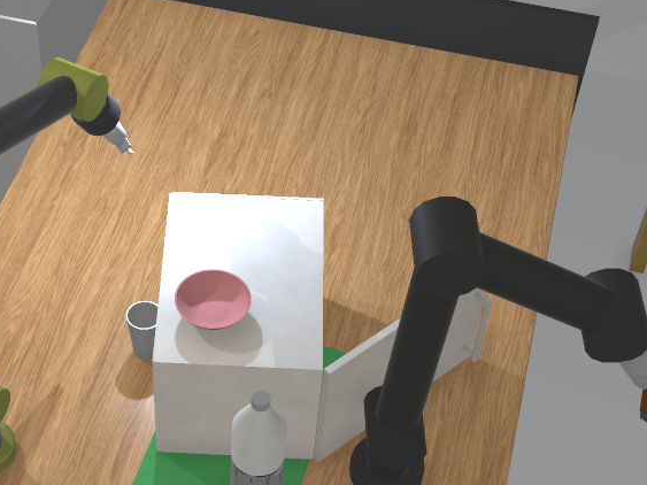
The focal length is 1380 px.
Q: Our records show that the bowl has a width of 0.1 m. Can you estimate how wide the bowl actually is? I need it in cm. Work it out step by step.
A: True span = 10.0 cm (from the question)
Answer: 10.0 cm
